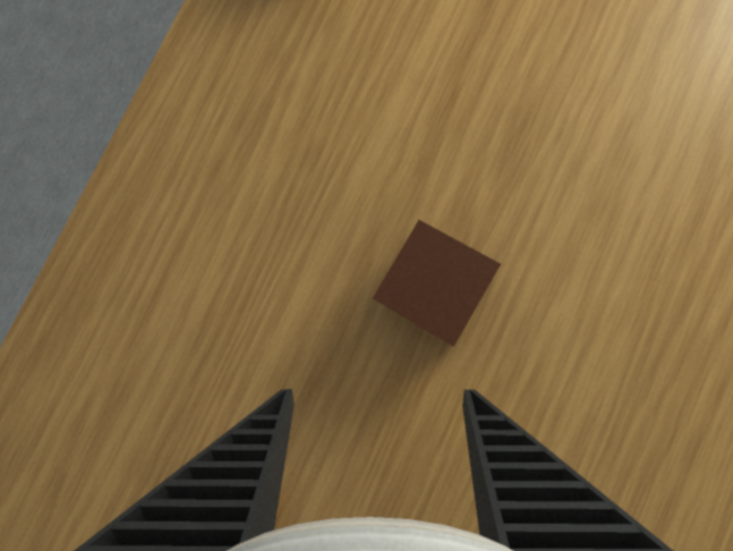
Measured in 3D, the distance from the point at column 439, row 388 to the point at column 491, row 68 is 15.7 cm.
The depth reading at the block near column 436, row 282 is 19.4 cm.
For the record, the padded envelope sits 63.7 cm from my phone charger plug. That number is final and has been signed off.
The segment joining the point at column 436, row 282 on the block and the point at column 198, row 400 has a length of 13.3 cm.
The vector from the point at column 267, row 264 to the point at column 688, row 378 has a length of 19.6 cm.
